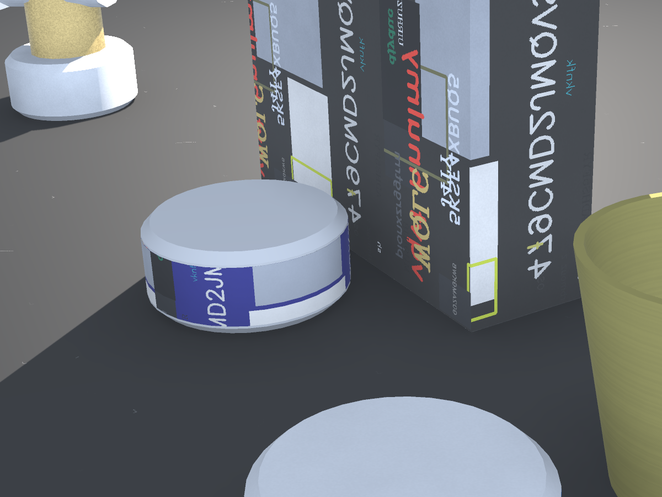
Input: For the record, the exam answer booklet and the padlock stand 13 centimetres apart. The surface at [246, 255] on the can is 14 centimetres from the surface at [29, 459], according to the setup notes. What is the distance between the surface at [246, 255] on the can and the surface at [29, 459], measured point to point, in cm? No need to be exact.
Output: Based on your figure, 14 centimetres.
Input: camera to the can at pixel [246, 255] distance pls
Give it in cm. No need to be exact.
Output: Depth: 58 centimetres.
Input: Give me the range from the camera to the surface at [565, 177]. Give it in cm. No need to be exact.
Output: It's 58 centimetres away.
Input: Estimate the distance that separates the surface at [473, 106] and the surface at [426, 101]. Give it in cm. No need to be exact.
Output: 4 centimetres
